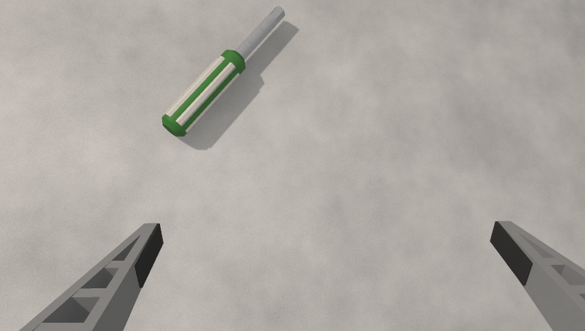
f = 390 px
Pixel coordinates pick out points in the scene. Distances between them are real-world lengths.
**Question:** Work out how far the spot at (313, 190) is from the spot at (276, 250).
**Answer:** 4.6 centimetres

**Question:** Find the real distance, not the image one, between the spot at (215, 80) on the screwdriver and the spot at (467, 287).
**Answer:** 21.8 centimetres

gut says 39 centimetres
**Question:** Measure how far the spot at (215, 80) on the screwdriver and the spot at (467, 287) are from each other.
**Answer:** 21.8 centimetres

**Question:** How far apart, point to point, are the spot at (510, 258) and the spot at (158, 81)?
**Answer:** 22.2 centimetres

